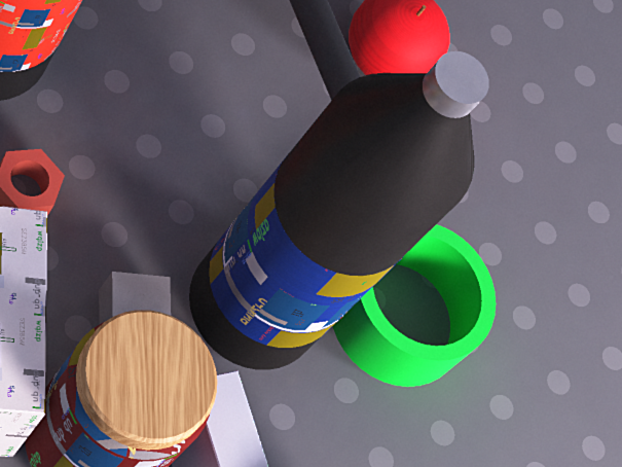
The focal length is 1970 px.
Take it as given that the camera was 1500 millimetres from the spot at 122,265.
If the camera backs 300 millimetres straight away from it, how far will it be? Going by the figure you gave, it's 1800 millimetres.
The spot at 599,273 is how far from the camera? The depth is 1661 millimetres.
